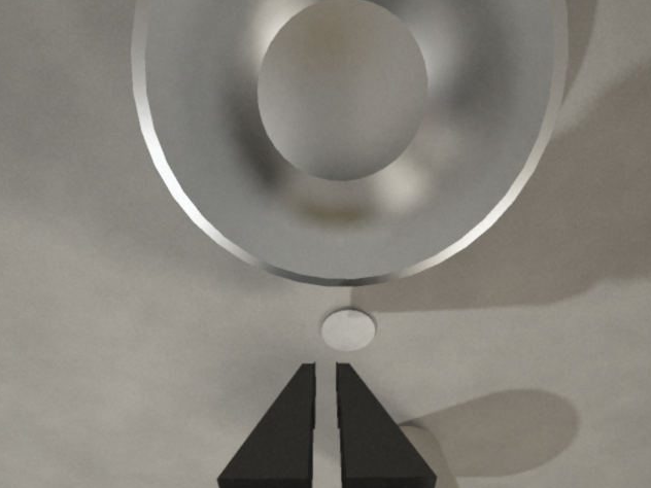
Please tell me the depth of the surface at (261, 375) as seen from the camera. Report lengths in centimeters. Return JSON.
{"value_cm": 17.5}
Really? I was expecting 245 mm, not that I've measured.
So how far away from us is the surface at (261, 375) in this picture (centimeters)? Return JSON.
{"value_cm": 17.5}
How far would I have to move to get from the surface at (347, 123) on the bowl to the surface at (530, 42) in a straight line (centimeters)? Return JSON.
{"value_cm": 5.2}
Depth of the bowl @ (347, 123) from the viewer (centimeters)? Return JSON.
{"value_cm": 11.5}
